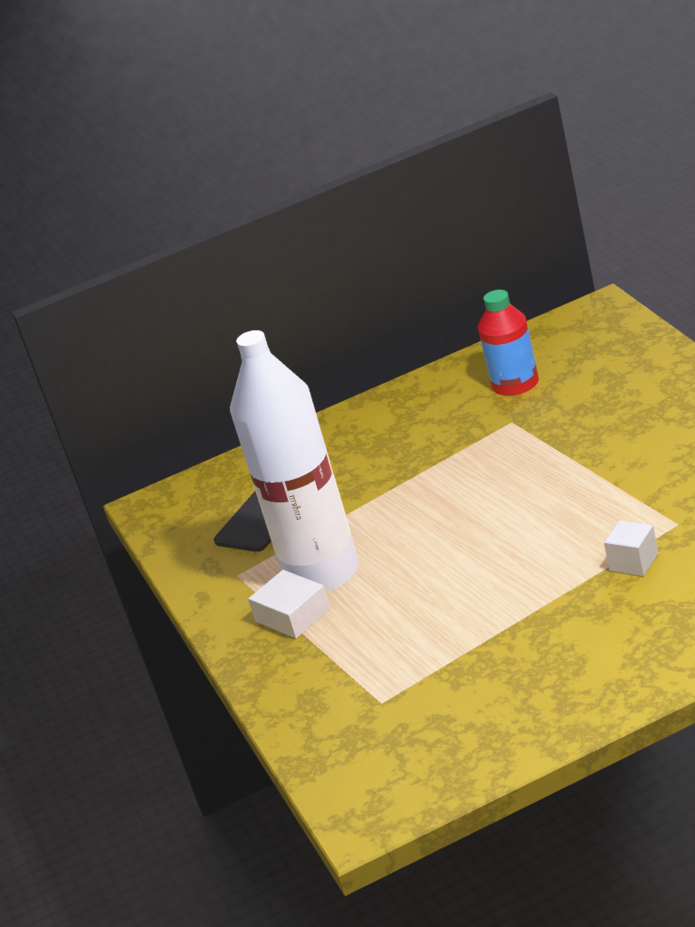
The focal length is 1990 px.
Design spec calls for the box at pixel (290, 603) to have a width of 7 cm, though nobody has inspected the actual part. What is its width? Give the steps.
Depth: about 219.0 cm
Endpoints: (264, 625), (314, 582)
Size in pixels = sqrt((314 - 264)^2 + (625 - 582)^2) = 66 px
Actual size = depth * size in pixels / focal length = 219.0 * 66 / 1990 = 7.3 cm
